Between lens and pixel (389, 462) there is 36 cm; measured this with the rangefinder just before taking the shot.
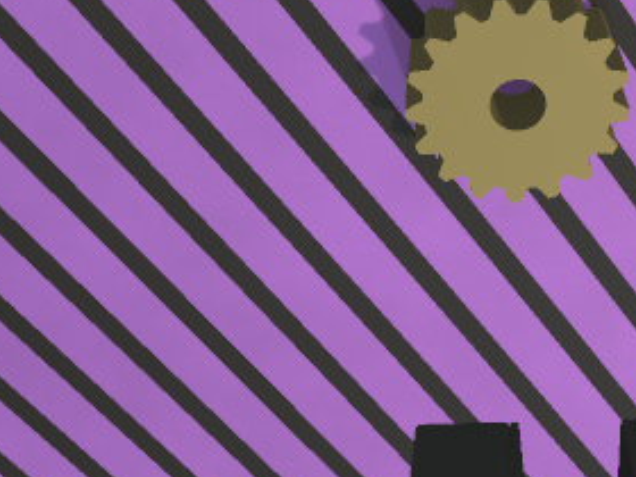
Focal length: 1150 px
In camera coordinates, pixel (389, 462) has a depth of 36 cm.
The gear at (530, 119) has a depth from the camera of 28 cm.
